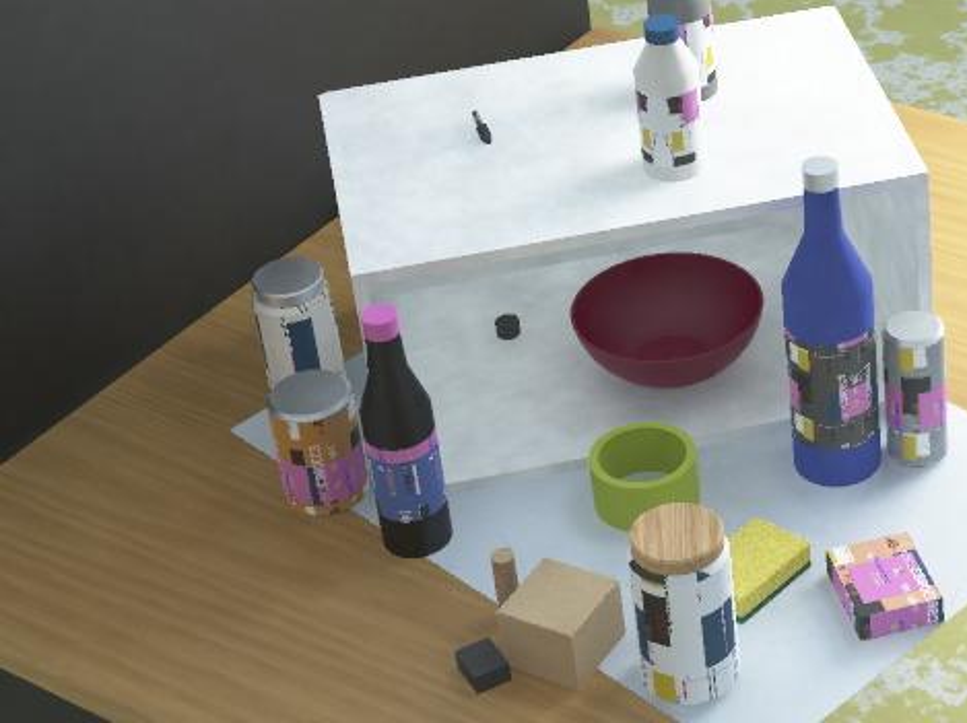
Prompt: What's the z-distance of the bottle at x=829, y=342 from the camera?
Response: ~7 ft

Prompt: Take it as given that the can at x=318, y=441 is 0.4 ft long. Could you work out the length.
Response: 0.4 ft

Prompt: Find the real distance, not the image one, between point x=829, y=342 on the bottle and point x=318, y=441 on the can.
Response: ~1.4 ft

